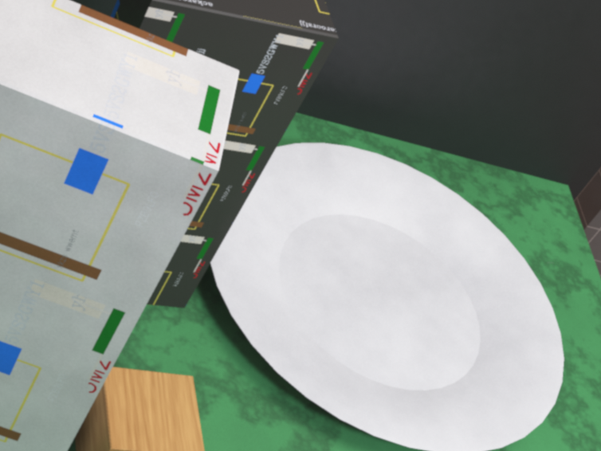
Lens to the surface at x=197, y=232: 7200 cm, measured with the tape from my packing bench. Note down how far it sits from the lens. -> That 7200 cm doesn't fit this picture. I'd estimate 61 cm.
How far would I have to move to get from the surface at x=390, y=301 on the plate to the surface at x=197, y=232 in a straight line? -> 14.8 cm
